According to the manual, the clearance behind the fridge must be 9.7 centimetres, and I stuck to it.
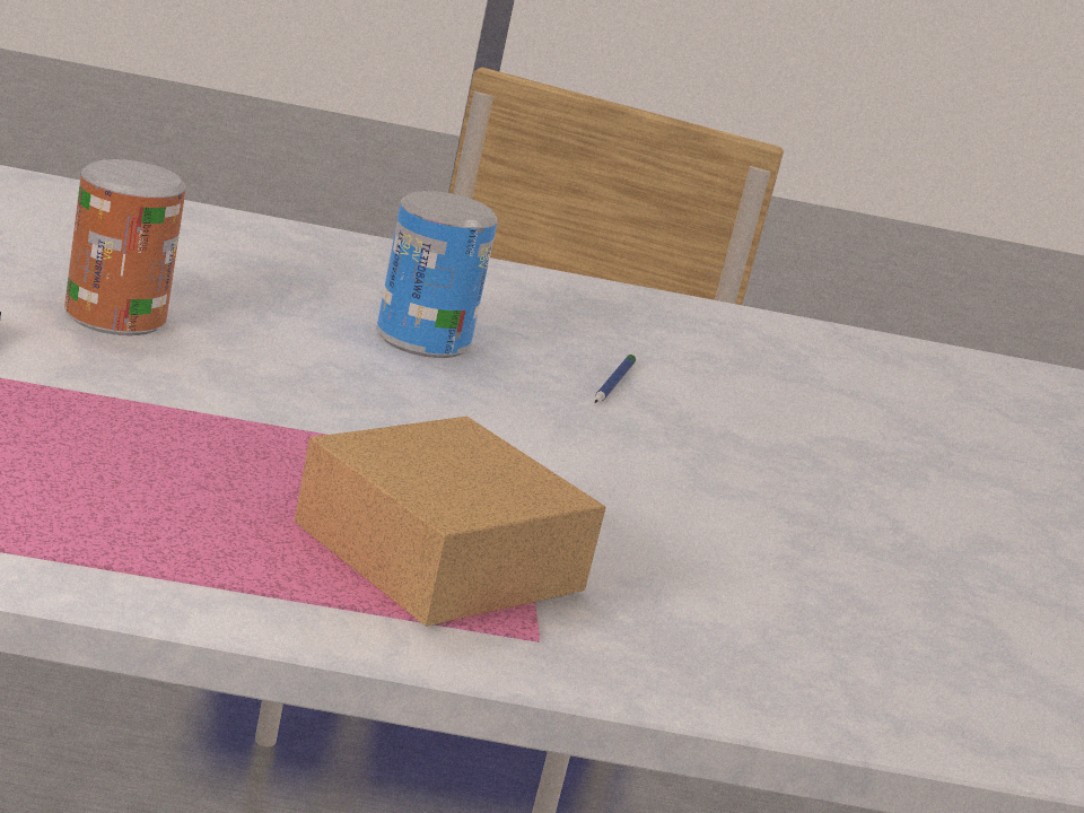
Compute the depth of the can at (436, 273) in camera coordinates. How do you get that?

Physical size ≈ 7.2 cm
Edge pixels: (389, 265), (484, 284)
Apparent size = √((484 - 389)² + (284 - 265)²) = 97 px
Focal length ≈ 1870 px
Depth = focal length · physical size / apparent size = 1870 · 7.2 / 97 = 138.8 cm
